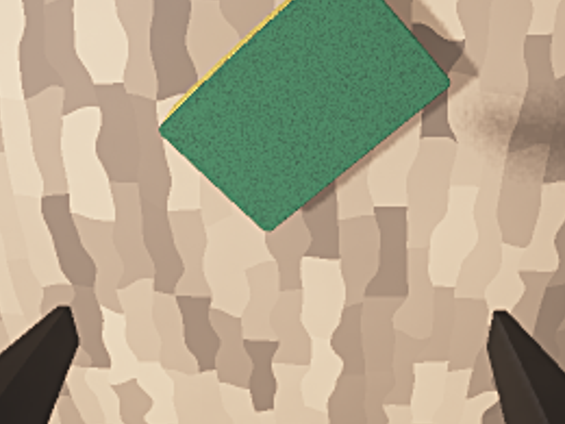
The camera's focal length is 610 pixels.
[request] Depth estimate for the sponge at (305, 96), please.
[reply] 10.3 in
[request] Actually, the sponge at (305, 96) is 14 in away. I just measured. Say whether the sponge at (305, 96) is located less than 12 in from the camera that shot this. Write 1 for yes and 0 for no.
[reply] 0
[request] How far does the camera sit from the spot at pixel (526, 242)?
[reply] 17.7 in
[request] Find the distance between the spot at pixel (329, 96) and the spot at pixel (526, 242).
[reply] 8.2 in
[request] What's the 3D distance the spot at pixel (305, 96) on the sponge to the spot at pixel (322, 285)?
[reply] 6.8 in
